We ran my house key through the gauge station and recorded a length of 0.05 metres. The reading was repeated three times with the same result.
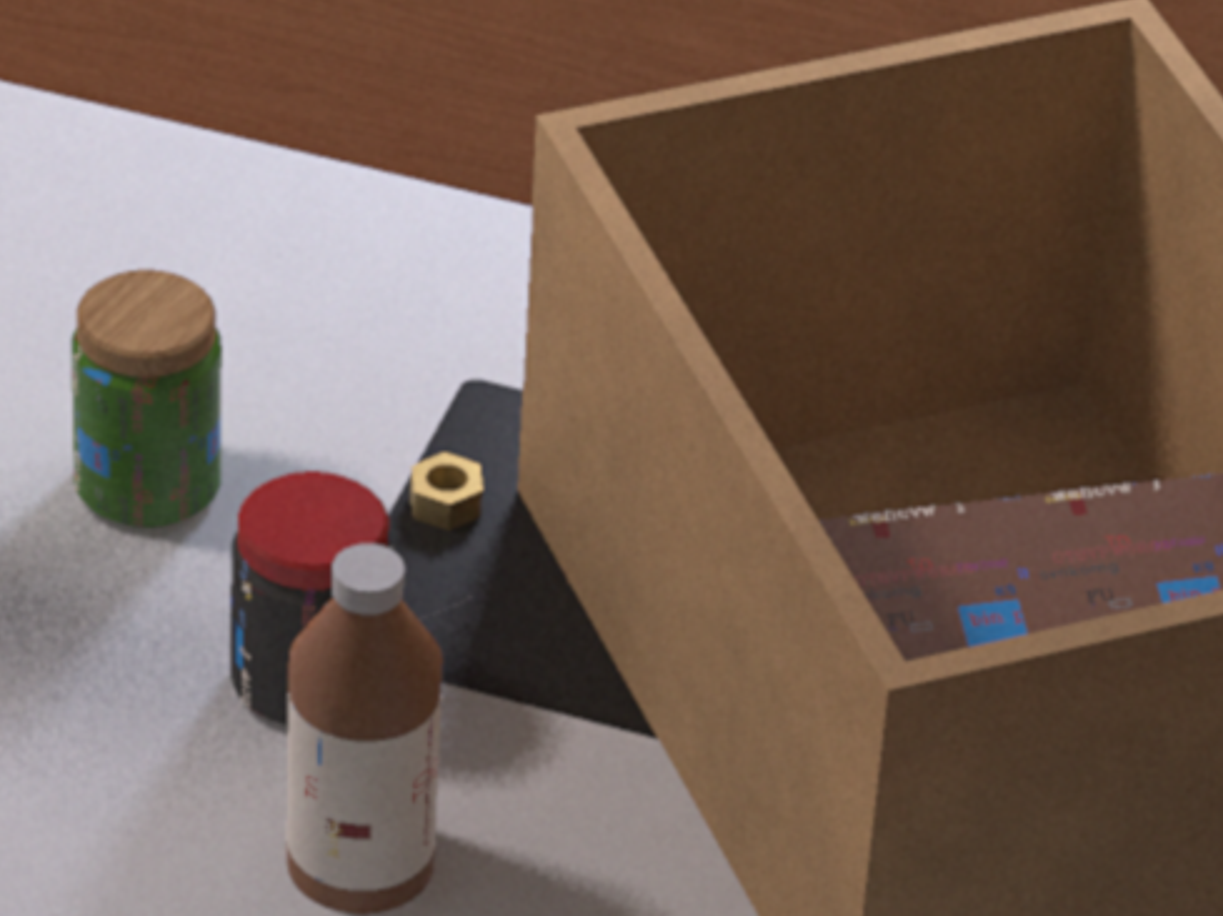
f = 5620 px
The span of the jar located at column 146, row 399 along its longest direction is 0.12 metres.
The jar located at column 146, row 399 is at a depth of 2.59 metres.
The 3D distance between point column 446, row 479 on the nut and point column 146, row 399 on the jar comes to 0.16 metres.
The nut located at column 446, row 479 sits 2.67 metres from the camera.
